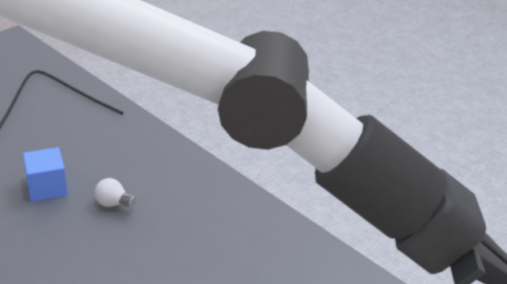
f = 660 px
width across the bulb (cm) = 3.6
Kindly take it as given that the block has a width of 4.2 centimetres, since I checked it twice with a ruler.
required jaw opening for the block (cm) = 4.2
